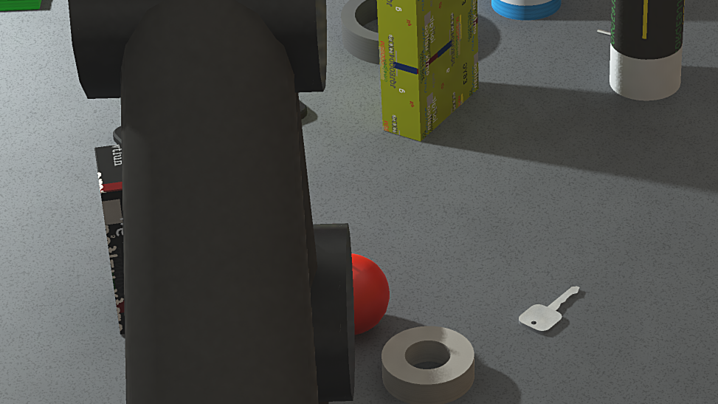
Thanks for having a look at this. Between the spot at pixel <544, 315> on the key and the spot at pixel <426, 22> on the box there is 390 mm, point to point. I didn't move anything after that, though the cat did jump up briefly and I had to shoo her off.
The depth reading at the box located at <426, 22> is 2293 mm.
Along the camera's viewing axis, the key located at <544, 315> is 2083 mm out.
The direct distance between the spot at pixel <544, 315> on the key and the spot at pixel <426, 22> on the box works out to 390 mm.
